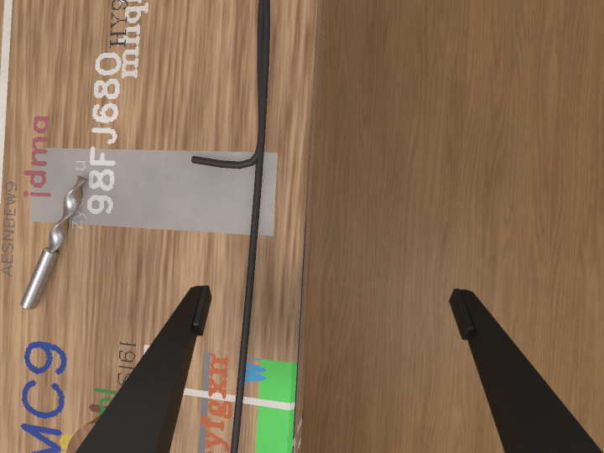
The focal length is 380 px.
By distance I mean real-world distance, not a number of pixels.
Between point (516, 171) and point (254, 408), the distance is 90 cm.
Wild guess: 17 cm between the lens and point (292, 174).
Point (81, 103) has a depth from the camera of 21 cm.
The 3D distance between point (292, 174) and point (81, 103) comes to 13 cm.
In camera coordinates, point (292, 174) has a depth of 19 cm.
